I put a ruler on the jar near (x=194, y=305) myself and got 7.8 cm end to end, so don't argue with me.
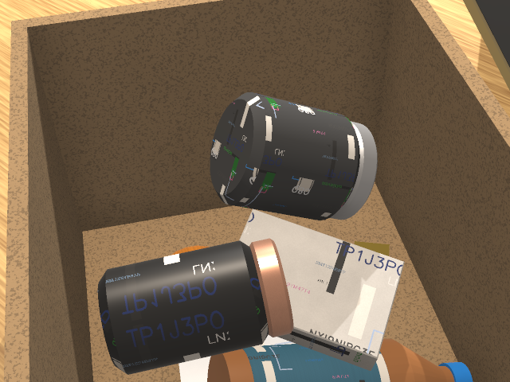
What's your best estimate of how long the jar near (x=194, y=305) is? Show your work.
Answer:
Actual size ≈ 7.8 cm (as stated)
Answer: 7.8 cm
